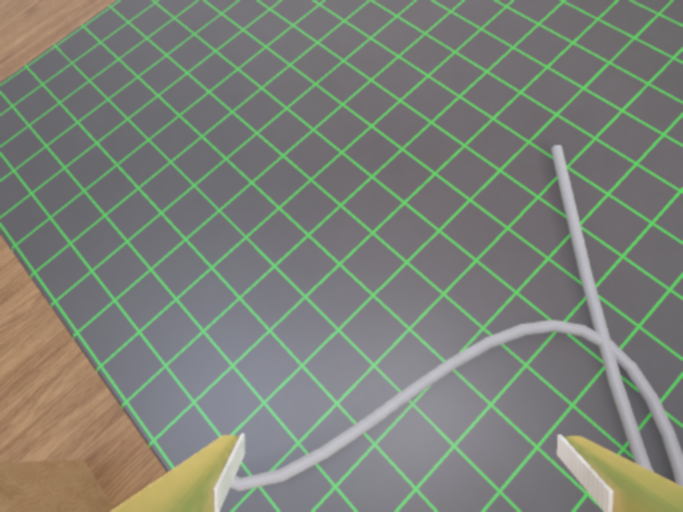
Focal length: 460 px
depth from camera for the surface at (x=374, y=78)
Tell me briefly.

I'd estimate 0.305 m.

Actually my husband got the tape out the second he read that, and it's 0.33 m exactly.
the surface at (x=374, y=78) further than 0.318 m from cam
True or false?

True.

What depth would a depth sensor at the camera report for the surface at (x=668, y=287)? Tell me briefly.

That's 0.251 m.

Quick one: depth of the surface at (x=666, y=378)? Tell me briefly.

It's 0.234 m away.

